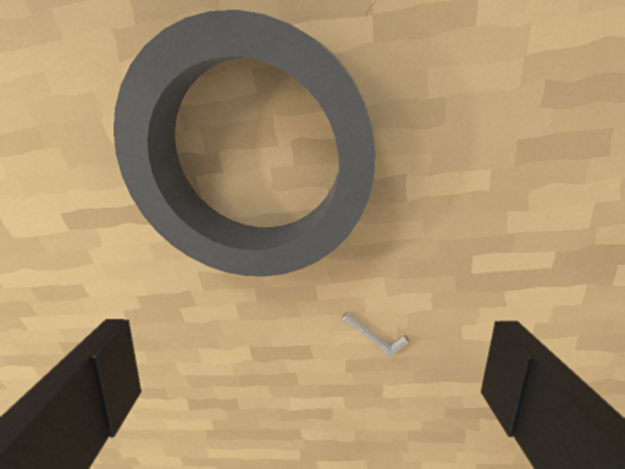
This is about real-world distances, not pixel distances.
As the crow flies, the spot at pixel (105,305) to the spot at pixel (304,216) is 13.6 centimeters.
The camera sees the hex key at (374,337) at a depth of 19.5 centimeters.
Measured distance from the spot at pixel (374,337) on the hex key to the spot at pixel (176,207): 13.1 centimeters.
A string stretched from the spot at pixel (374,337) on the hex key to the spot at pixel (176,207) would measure 13.1 centimeters.
